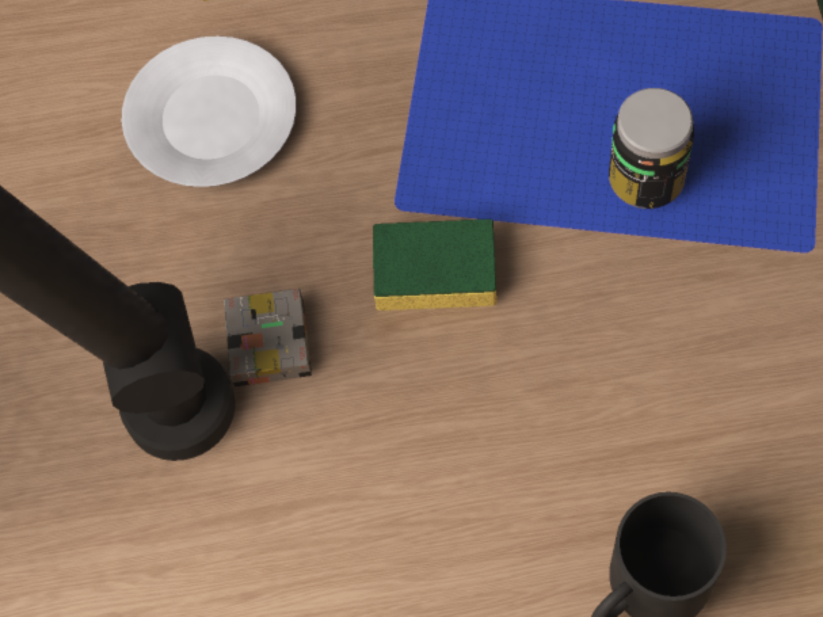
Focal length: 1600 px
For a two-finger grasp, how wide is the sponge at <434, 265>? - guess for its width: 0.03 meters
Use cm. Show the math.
Depth ≈ 140.5 cm
Edge pixels: (373, 267), (494, 262)
Apparent span = √((494 - 373)² + (267 - 262)²) = 121 px
Actual span = depth · apparent span / focal length = 140.5 · 121 / 1600 = 10.6 cm
